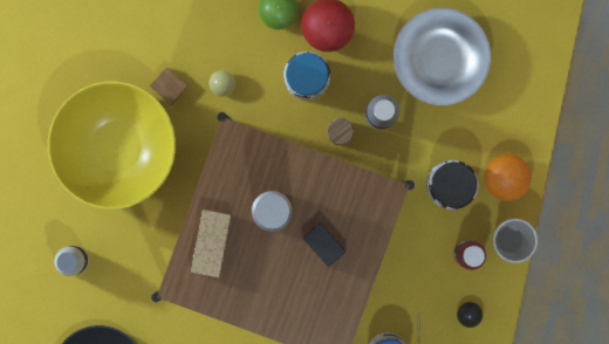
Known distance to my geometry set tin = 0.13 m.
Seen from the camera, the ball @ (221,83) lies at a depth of 3.2 m.
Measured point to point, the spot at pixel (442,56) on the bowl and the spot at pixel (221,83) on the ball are 0.3 m apart.
